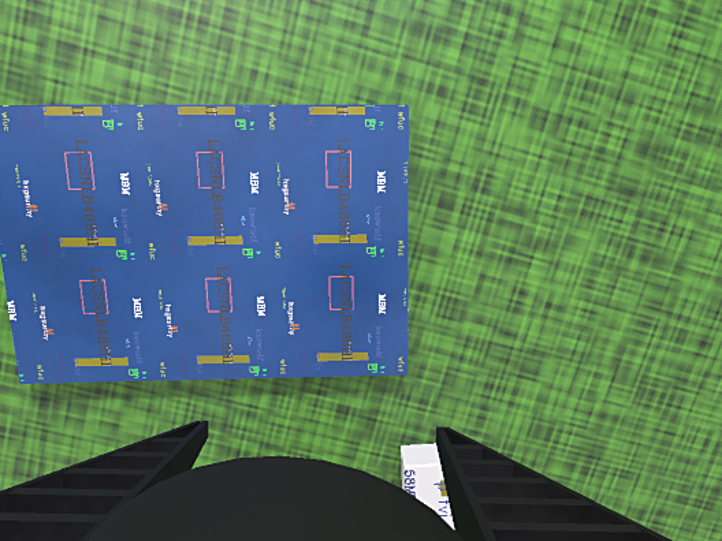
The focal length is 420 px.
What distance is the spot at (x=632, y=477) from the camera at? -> approx. 9.7 inches
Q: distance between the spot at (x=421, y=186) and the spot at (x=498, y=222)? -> approx. 1.8 inches
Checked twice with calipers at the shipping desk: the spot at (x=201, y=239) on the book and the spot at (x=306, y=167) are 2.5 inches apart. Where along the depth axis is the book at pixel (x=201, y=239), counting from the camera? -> approx. 8.3 inches
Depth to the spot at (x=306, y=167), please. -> approx. 8.1 inches
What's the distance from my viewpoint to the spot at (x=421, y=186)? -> approx. 8.6 inches
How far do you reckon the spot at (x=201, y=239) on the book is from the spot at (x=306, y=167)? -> 2.5 inches
